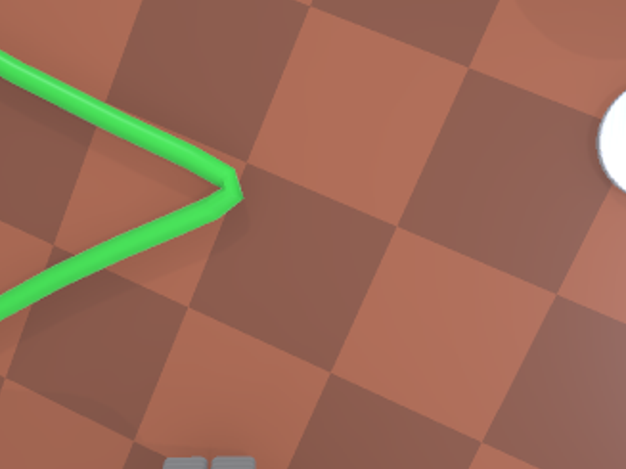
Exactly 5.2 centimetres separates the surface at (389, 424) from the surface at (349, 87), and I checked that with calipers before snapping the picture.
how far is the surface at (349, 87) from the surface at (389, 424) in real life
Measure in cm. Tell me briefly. Between the surface at (389, 424) and the surface at (349, 87), the distance is 5.2 centimetres.
